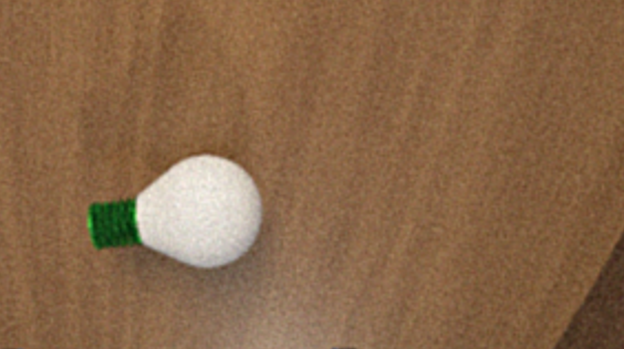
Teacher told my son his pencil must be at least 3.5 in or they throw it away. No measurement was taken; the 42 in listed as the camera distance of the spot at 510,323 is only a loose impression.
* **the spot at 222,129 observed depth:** 6.8 in
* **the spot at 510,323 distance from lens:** 9.3 in
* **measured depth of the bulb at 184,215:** 6 in
